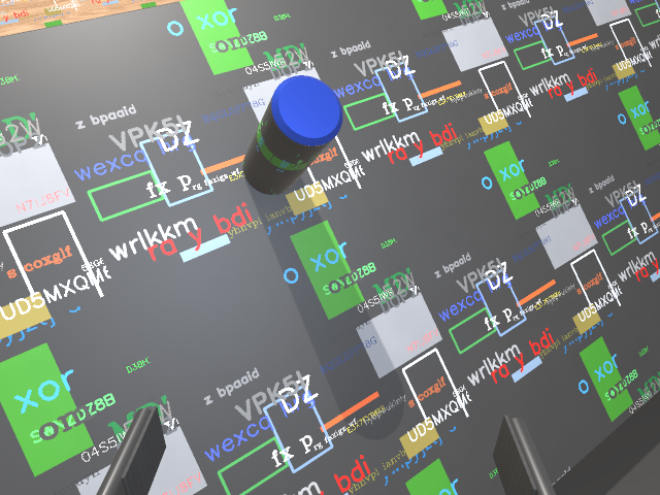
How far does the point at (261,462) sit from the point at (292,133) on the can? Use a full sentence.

The distance from the point at (292,133) on the can to the point at (261,462) is 280 millimeters.

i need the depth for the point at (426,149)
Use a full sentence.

The distance between the lens and the point at (426,149) is 512 millimeters.

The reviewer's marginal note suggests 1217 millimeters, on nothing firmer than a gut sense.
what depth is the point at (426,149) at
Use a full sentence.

The point at (426,149) is at a depth of 512 millimeters.

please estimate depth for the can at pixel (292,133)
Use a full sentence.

Along the camera's viewing axis, the can at pixel (292,133) is 315 millimeters out.

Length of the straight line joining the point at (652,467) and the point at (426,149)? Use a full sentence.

The direct distance between the point at (652,467) and the point at (426,149) works out to 486 millimeters.

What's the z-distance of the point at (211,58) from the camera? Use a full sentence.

The camera is separated from the point at (211,58) by 445 millimeters.

